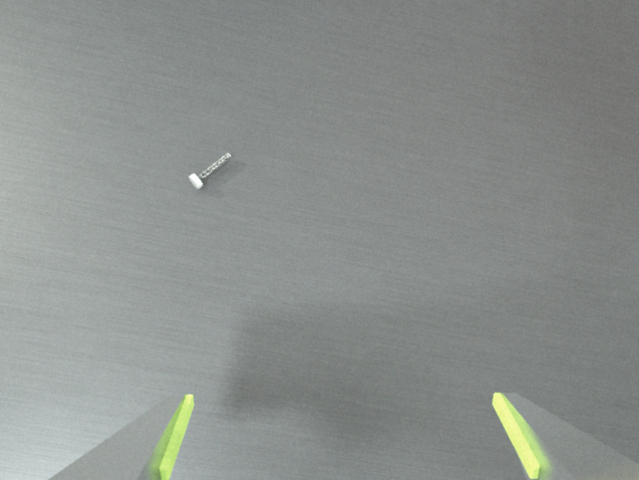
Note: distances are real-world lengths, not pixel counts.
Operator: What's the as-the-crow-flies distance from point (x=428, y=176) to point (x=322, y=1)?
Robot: 4.5in.
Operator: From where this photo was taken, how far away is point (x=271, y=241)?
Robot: 9.5in.
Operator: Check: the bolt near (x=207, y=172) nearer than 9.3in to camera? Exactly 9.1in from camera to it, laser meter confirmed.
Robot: Yes.
